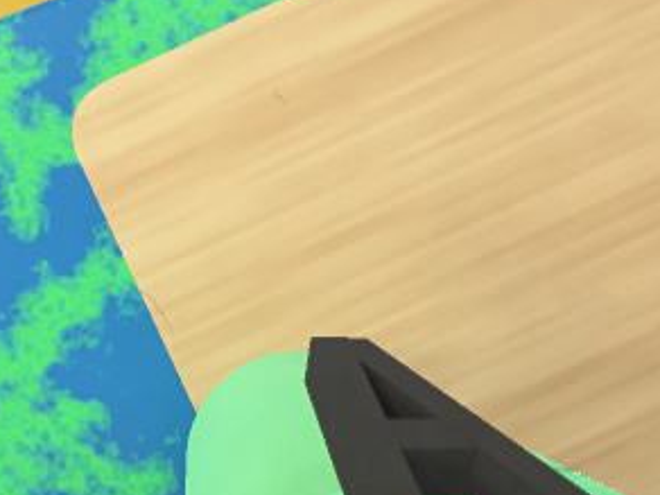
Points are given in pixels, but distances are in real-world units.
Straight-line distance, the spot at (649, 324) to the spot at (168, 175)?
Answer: 12.3 cm.
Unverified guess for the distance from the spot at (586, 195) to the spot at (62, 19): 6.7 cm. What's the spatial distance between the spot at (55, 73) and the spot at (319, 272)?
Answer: 8 cm.
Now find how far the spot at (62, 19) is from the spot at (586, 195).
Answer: 13.4 cm.
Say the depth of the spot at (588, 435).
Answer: 27.2 cm.
